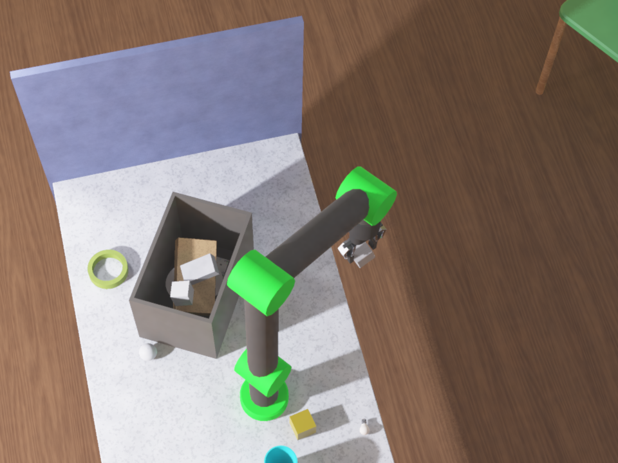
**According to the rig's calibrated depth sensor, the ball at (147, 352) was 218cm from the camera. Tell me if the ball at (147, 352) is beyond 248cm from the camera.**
no

